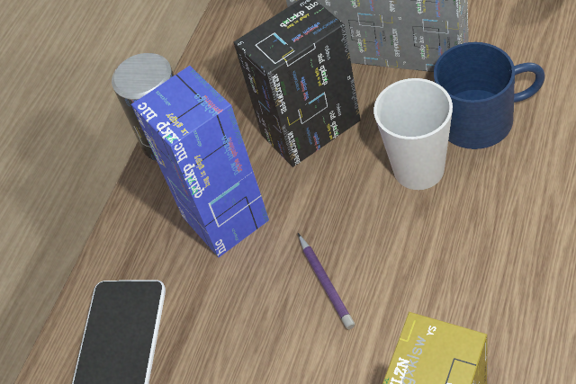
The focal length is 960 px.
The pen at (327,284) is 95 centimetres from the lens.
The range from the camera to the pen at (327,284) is 95 centimetres.
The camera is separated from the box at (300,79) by 95.9 centimetres.
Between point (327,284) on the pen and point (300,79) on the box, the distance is 20.5 centimetres.
